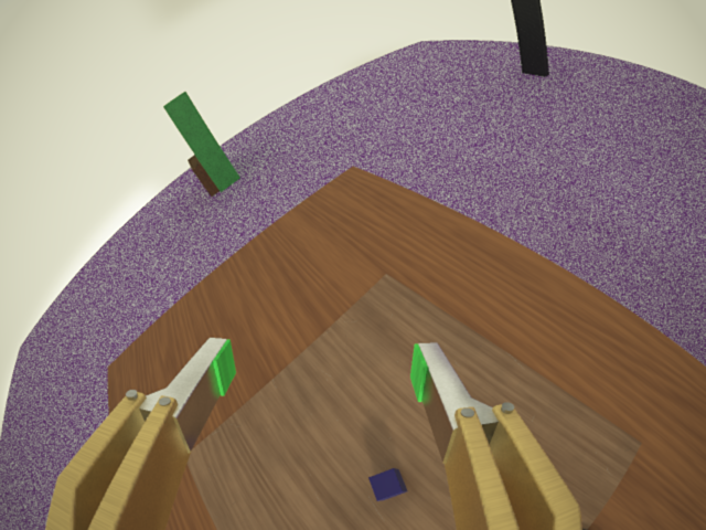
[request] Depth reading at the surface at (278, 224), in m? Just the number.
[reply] 0.665
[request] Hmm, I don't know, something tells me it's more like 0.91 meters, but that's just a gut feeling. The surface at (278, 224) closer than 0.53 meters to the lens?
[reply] No.
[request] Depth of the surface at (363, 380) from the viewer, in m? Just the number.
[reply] 0.365
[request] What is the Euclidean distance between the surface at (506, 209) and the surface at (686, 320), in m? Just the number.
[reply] 0.936
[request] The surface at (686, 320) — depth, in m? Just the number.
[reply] 0.611
